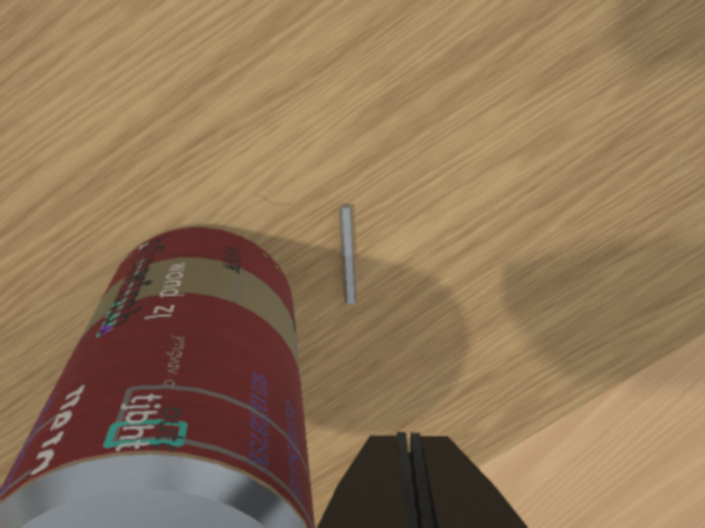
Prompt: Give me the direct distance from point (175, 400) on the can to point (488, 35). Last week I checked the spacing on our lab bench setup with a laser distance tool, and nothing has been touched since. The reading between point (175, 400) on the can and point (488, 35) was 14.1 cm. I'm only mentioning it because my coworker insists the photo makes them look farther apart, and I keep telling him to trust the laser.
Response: 14.1 cm

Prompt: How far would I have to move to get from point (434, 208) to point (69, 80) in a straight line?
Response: 11.9 cm

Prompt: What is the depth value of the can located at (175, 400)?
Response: 11.1 cm

